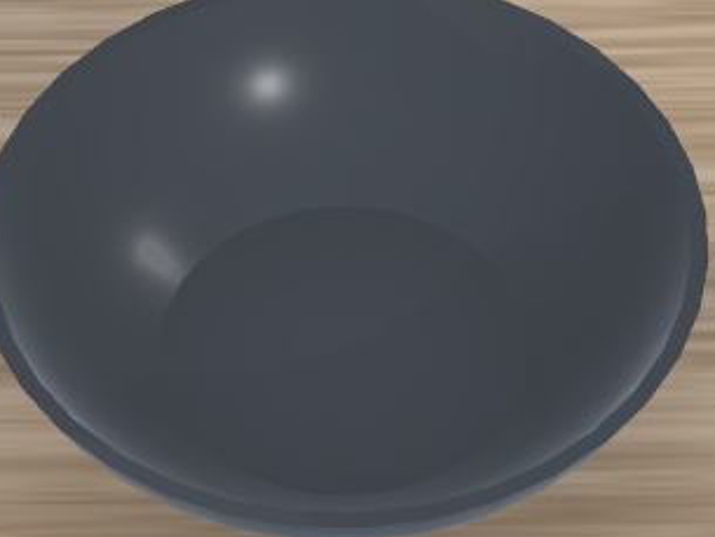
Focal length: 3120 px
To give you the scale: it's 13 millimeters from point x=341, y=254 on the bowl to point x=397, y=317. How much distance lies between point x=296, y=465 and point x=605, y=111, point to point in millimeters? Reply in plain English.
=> Straight line: 61 millimeters.
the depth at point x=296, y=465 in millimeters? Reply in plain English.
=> That's 387 millimeters.
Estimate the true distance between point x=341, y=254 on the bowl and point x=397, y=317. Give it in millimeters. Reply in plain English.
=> It's 13 millimeters.
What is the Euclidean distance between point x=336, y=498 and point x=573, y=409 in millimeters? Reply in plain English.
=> Straight line: 31 millimeters.
